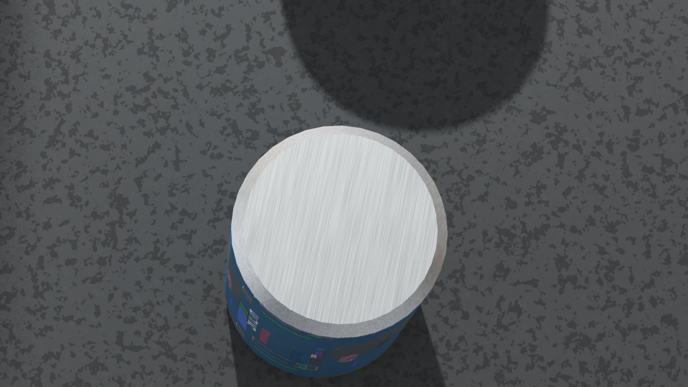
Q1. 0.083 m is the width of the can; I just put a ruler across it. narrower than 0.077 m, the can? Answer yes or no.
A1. No

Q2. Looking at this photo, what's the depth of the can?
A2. 0.721 m

